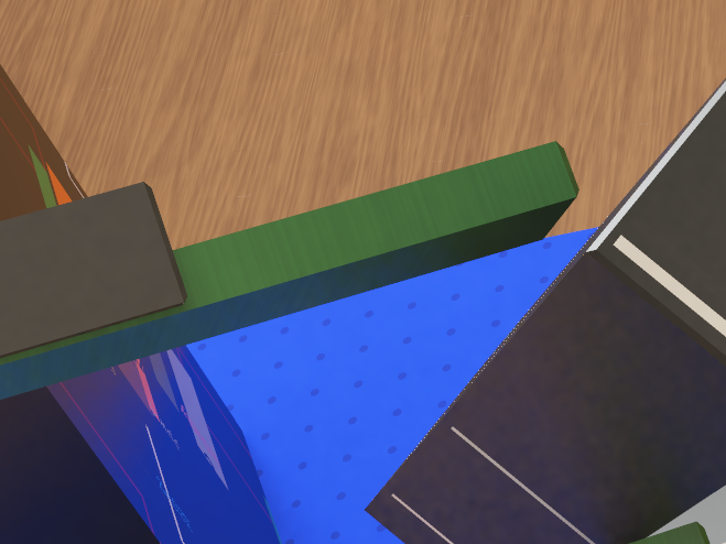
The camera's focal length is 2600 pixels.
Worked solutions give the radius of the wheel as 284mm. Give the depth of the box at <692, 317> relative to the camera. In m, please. Approximately 0.319 meters.
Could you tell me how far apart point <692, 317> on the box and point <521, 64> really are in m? approx 2.037 meters
